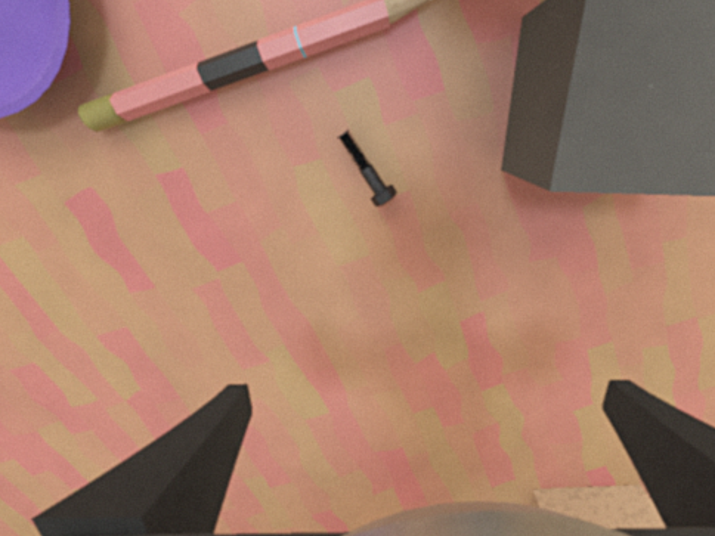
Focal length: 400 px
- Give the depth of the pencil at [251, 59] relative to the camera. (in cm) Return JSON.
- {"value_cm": 14.6}
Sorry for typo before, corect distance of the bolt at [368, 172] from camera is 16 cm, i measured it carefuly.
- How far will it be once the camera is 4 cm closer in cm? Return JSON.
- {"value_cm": 12}
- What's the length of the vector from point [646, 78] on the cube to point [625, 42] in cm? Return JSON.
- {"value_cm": 1.1}
